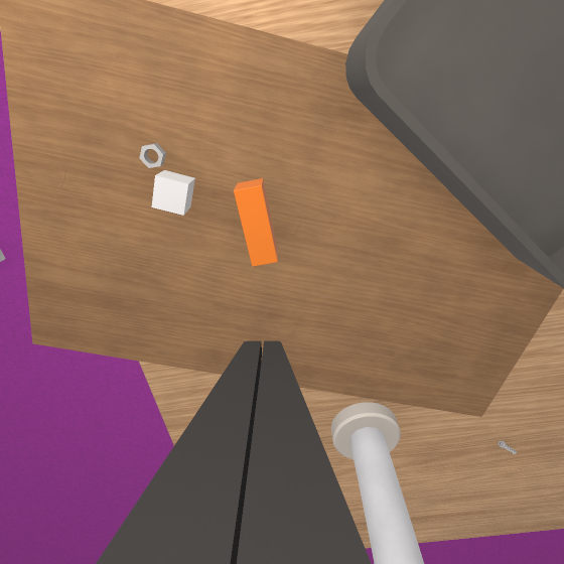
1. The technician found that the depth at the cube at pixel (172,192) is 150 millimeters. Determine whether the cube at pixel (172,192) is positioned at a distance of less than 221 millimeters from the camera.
Yes
